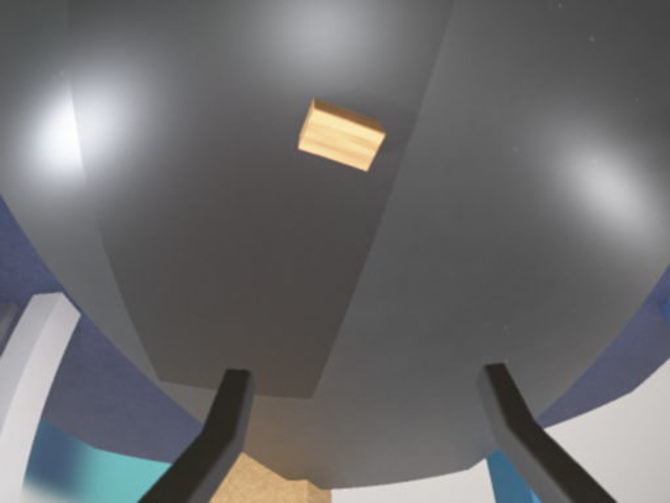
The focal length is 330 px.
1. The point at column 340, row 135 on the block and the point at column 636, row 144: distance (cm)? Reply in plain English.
The 3D distance between the point at column 340, row 135 on the block and the point at column 636, row 144 comes to 23.5 cm.
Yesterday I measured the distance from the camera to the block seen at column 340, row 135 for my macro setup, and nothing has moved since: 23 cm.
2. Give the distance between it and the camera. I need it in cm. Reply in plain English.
The camera is separated from the block seen at column 340, row 135 by 23 cm.
